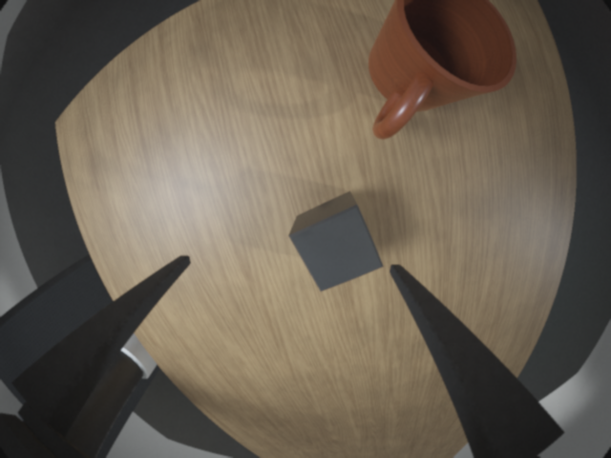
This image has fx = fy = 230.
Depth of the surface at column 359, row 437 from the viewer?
Around 13 inches.

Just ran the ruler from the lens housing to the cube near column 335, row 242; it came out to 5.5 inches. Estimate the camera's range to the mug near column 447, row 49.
That's 4.4 inches.

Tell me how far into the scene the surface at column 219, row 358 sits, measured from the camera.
The depth is 10.2 inches.

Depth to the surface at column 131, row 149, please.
That's 6.9 inches.

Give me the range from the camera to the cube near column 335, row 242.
Based on your figure, 5.5 inches.

